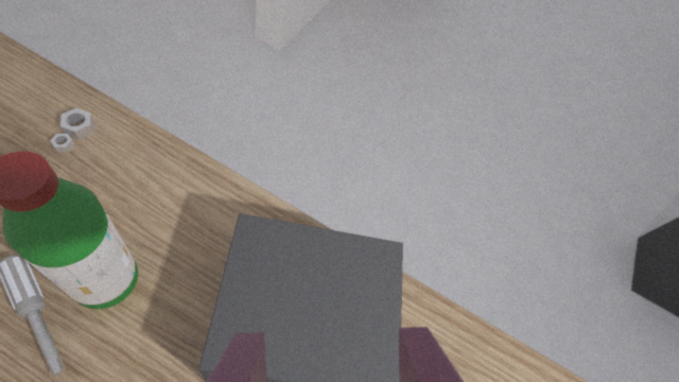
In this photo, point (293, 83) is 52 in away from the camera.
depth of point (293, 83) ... 52 in
